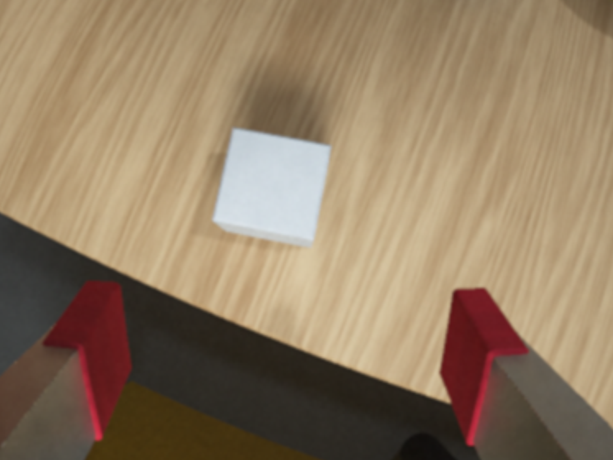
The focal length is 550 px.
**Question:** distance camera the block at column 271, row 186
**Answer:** about 21.3 cm

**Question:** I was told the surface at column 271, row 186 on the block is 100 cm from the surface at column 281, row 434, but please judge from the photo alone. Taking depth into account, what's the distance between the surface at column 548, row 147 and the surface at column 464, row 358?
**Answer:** about 18.7 cm

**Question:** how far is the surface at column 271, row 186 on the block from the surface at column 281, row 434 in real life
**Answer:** about 98.1 cm

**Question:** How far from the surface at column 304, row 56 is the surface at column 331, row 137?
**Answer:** about 4.4 cm

